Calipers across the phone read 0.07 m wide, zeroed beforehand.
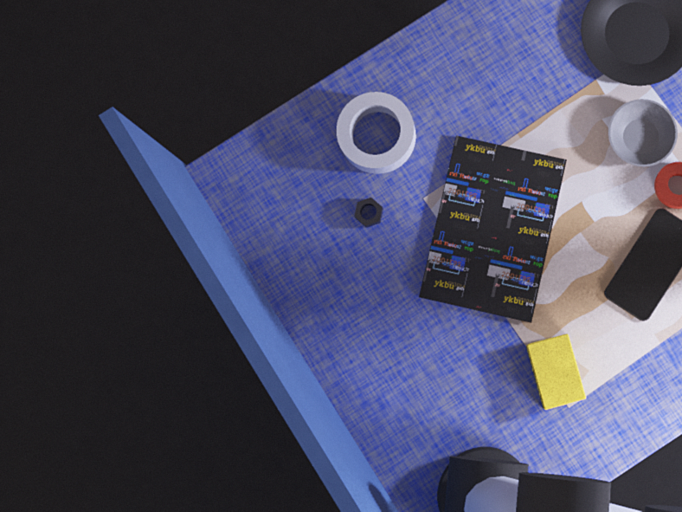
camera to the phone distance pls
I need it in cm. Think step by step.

Real size = 7.0 cm (as stated)
Opposite edges: (630, 250), (674, 278)
Size in the image = sqrt((674 - 630)**2 + (278 - 250)**2) = 52 px
Focal length ~ 1300 px
Distance = focal length * real size / size in the image = 1300 * 7.0 / 52 = 175.0 cm
